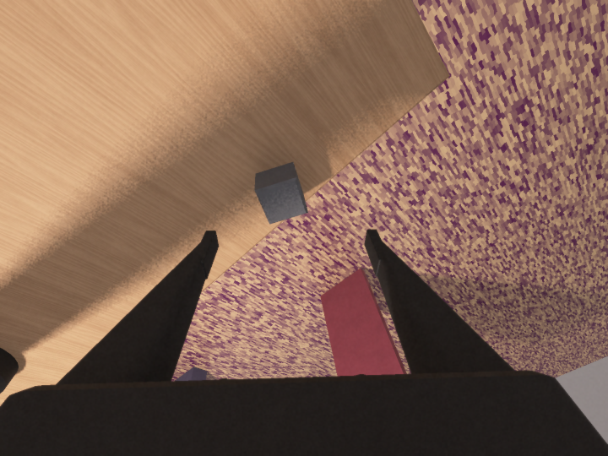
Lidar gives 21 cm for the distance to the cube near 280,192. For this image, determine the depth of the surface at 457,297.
230.5 cm

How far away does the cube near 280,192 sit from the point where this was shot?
21 cm

